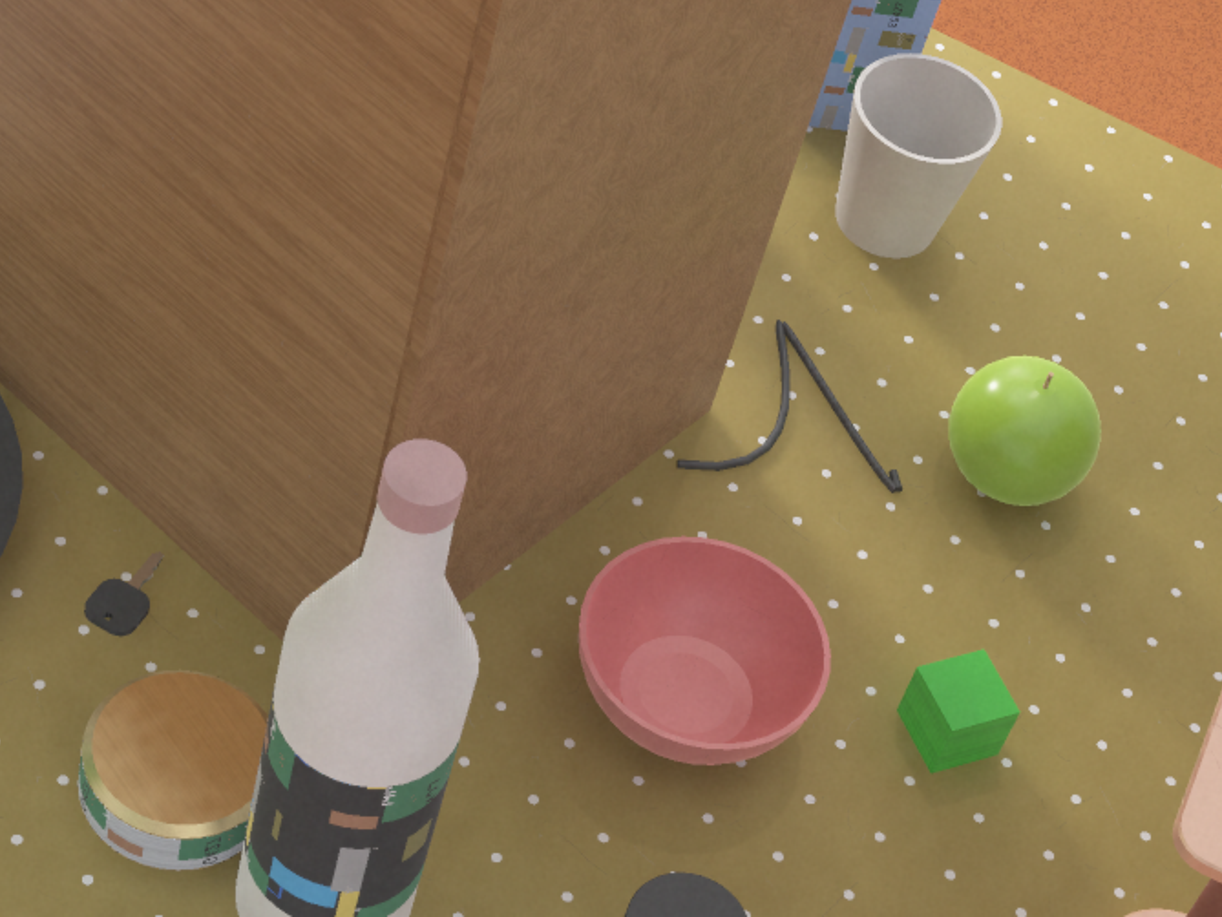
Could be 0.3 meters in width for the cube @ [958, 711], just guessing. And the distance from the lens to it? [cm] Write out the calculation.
Physical size ≈ 4.9 cm
Edge pixels: (912, 735), (1003, 685)
Size in the image = √((1003 - 912)² + (735 - 685)²) = 104 px
Focal length ≈ 3110 px
Distance = focal length · physical size / size in the image = 3110 · 4.9 / 104 = 146.5 cm
